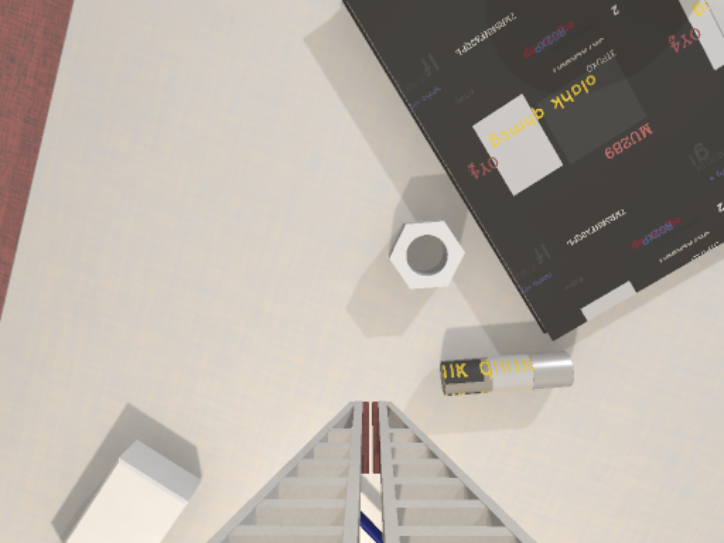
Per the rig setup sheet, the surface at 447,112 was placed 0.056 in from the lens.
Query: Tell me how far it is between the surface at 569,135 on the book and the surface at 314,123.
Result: 4.9 in.
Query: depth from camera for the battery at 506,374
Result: 9.4 in.
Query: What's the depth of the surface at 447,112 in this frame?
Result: I think there's been a mix-up: it looks like 8.9 in, not 0.056 in.
